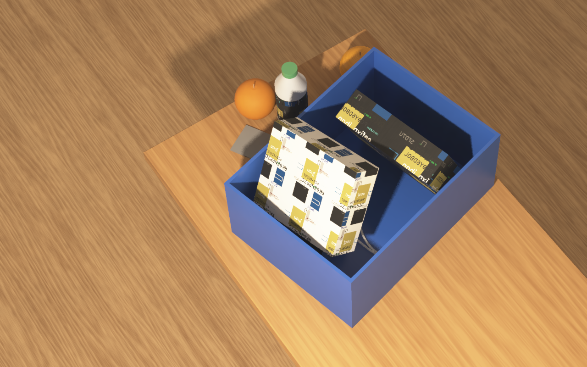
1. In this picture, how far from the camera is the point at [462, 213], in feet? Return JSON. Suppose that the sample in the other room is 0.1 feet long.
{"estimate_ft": 8.8}
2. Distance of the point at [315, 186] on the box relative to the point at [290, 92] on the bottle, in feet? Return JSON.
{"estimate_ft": 0.9}
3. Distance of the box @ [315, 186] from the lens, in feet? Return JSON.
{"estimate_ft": 8.3}
